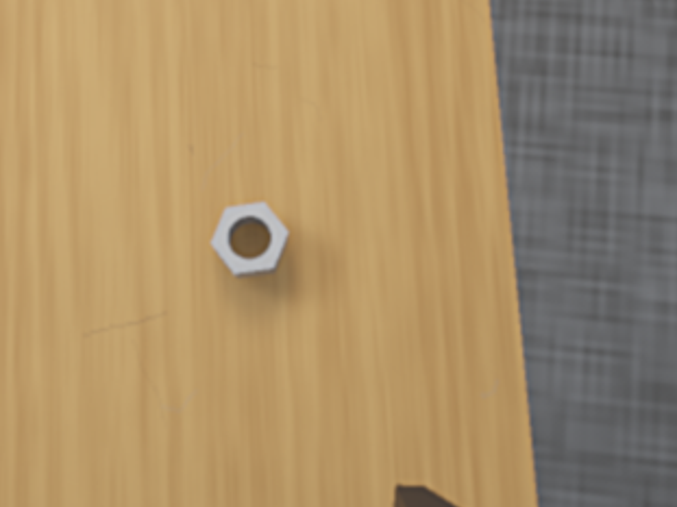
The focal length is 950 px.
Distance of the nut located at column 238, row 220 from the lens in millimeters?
Looks like 274 mm.
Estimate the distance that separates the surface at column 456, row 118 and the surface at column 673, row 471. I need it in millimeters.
Close to 115 mm.
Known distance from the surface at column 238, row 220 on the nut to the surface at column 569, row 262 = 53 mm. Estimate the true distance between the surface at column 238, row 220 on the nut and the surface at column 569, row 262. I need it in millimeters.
I get 53 mm.
